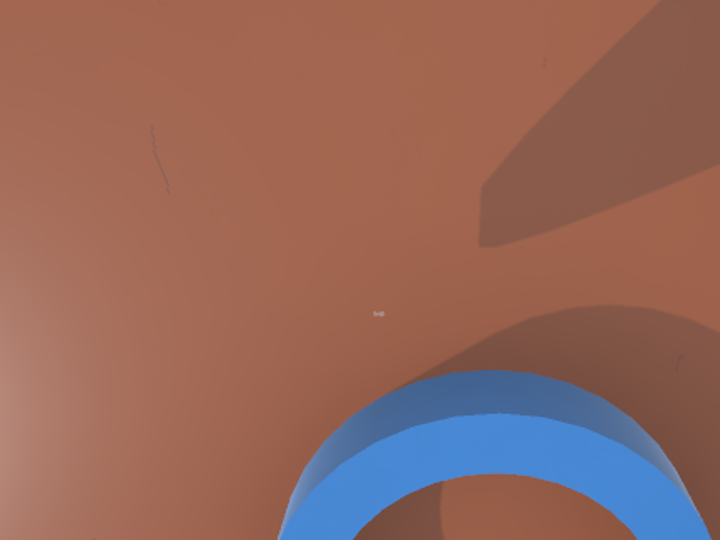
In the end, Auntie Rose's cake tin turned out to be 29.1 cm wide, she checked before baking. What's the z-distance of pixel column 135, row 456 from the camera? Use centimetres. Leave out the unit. 21.6
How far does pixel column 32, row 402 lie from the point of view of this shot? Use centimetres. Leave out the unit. 21.4
